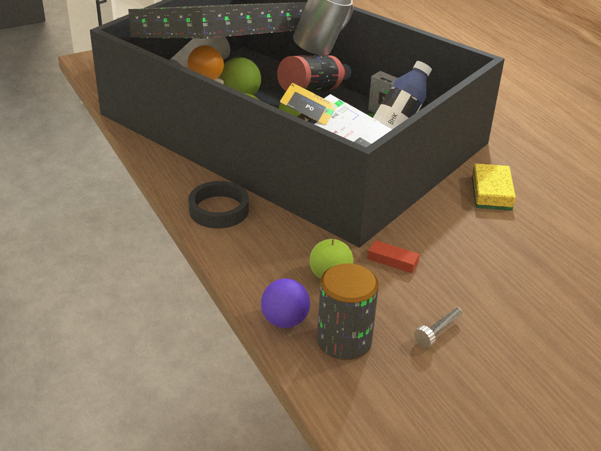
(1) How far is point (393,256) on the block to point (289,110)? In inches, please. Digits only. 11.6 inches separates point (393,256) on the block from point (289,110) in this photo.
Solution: 11.6
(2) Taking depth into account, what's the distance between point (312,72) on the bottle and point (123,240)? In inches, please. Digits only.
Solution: 34.6
